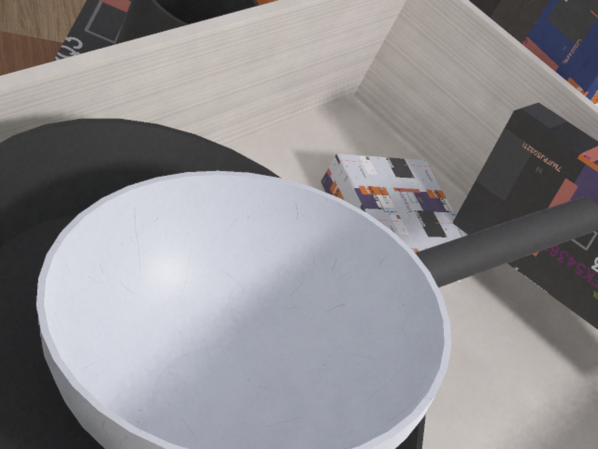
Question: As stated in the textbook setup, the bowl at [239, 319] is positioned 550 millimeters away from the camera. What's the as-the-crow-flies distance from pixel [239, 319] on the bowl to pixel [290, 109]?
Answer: 279 millimeters

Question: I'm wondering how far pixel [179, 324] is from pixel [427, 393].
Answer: 135 millimeters

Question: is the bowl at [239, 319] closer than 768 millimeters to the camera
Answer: Yes

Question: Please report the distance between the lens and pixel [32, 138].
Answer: 527 millimeters

